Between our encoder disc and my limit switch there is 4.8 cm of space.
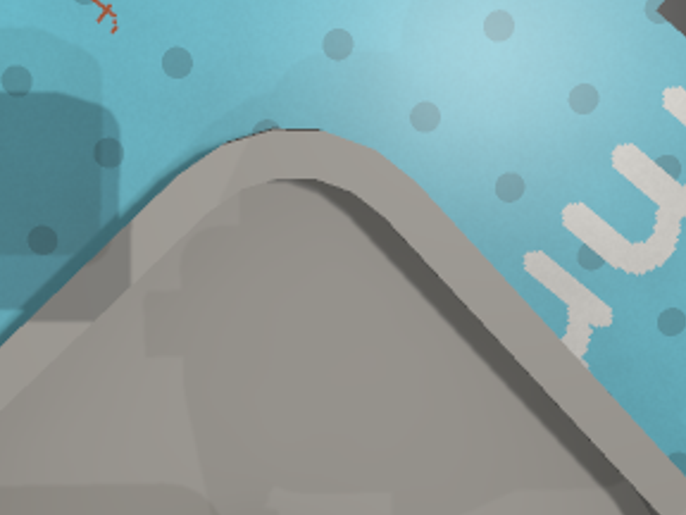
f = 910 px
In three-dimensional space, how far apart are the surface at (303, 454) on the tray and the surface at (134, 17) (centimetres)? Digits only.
8.4
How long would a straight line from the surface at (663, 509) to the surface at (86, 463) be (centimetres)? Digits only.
10.1
